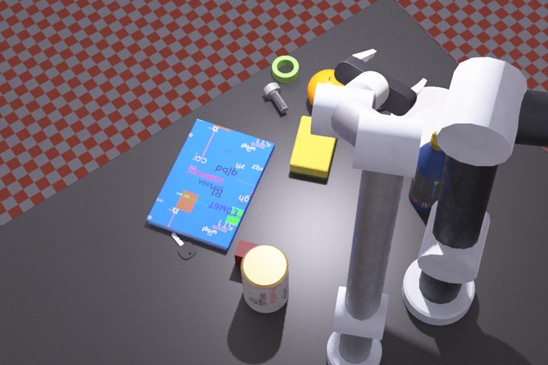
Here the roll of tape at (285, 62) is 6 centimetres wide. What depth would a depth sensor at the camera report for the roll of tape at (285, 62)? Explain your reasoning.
Physical span = 6.0 cm (your figure)
Endpoints: (272, 69), (298, 69)
Apparent span = 298 - 272 = 26 px
Focal length ≈ 1000 px
Distance = focal length * physical span / apparent span = 1000 * 6.0 / 26 = 230.8 cm
